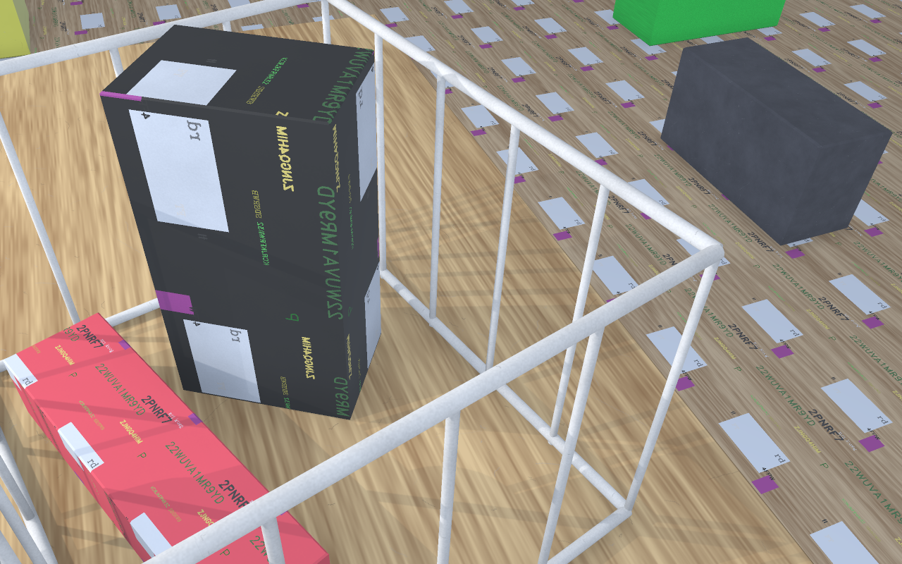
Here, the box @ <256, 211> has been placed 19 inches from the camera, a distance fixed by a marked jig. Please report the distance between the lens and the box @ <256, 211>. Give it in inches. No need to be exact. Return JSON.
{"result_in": 19}
